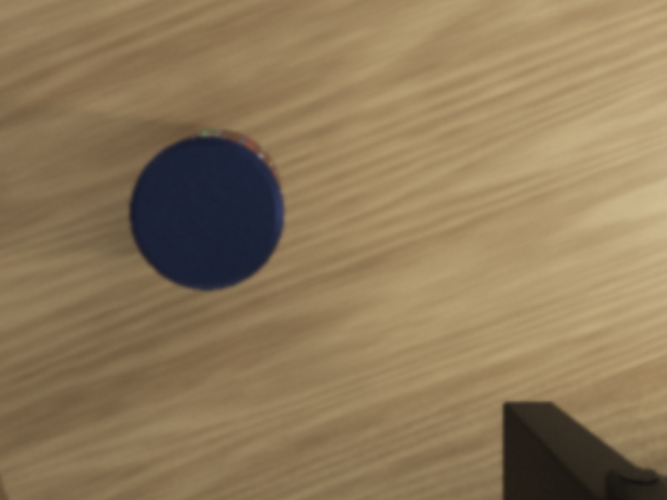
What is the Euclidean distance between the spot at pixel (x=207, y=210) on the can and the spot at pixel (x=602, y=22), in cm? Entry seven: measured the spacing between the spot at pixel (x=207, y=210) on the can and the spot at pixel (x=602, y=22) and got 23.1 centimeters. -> 23.1 cm
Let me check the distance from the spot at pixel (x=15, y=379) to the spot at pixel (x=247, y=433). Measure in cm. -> about 12.3 cm
